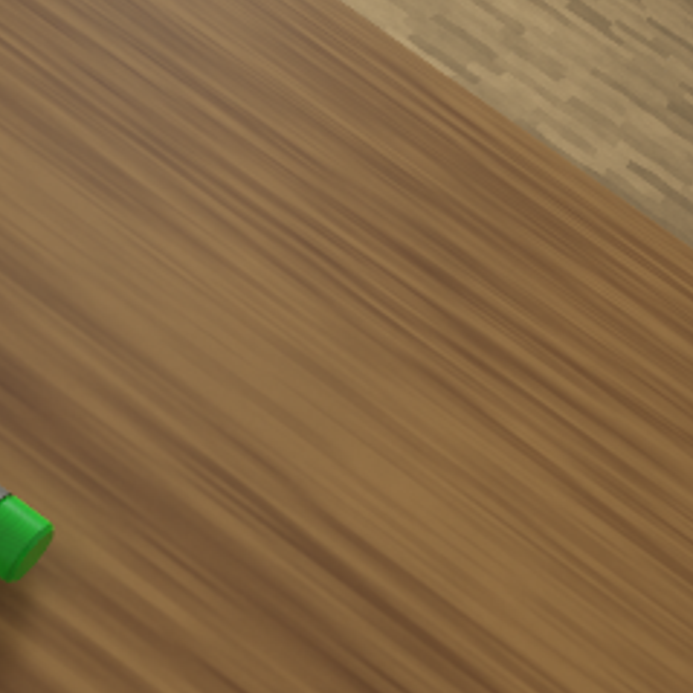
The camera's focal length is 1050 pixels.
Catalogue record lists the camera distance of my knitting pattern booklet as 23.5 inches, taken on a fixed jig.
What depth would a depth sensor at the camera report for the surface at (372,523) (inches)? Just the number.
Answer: 9.7
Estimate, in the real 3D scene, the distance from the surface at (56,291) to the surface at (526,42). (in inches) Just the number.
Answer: 87.9
